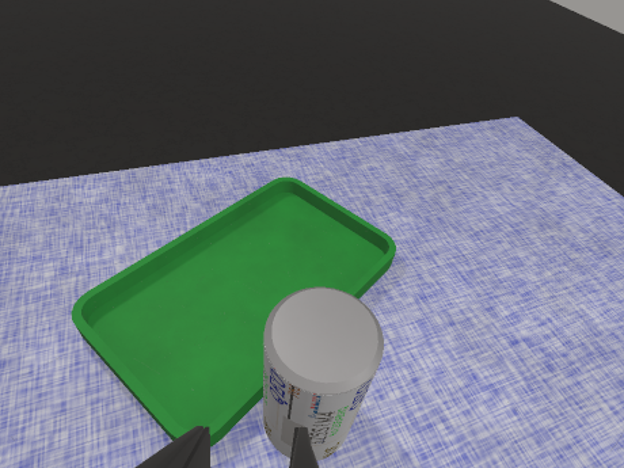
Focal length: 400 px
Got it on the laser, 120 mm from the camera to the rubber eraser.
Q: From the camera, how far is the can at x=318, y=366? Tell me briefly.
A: About 203 mm.
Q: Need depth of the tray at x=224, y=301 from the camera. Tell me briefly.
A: Looks like 366 mm.
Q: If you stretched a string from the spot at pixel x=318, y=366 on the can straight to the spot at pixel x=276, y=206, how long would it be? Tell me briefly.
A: I get 281 mm.
